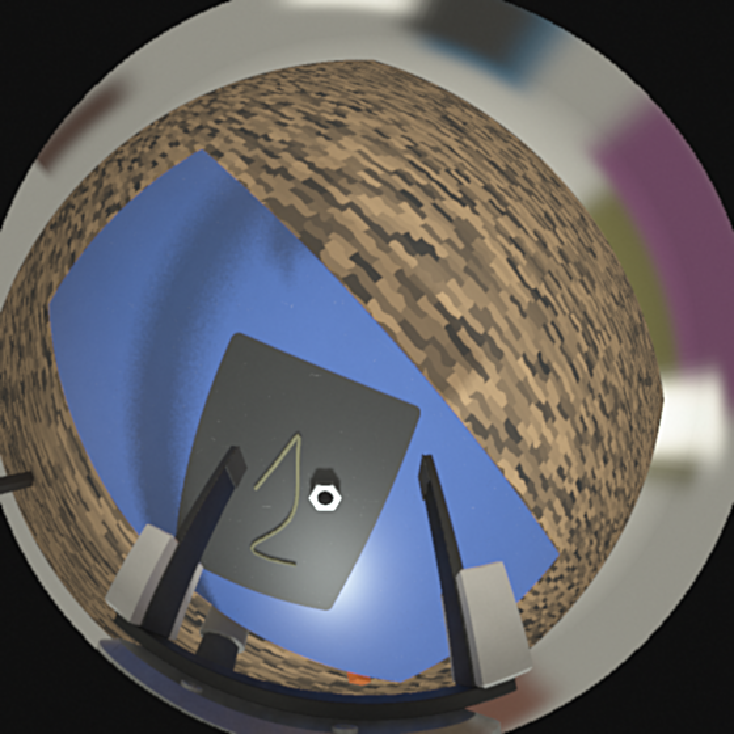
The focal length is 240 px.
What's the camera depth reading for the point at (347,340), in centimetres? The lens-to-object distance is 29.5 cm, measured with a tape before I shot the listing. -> The depth of the point at (347,340) is 29.5 cm.
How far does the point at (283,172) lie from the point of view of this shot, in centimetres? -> The point at (283,172) sits 122.2 cm from the camera.
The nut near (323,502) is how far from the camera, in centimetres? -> The distance between the lens and the nut near (323,502) is 25.7 cm.
